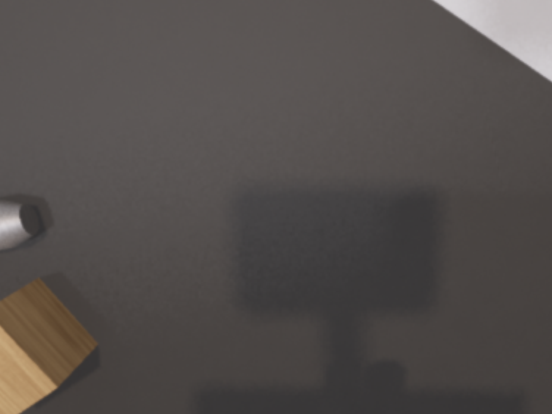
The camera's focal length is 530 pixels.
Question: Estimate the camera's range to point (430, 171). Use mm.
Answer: ~172 millimeters

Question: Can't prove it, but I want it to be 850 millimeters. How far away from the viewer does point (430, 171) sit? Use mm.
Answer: ~172 millimeters

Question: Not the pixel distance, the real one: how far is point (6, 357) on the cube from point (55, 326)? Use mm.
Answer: ~20 millimeters

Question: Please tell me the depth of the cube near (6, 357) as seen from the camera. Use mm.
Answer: ~163 millimeters

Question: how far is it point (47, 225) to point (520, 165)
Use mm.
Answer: ~160 millimeters

